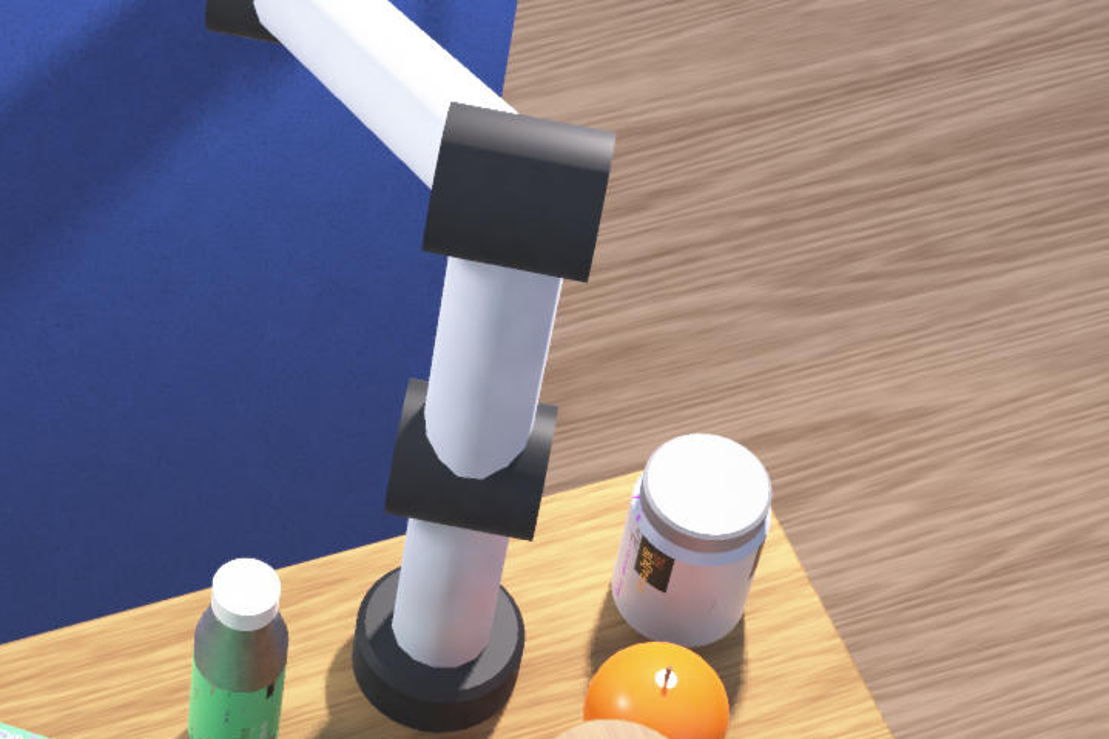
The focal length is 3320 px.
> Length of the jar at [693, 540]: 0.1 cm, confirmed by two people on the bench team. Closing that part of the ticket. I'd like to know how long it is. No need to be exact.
0.1 cm can't be right. It looks like about 0.1 m.
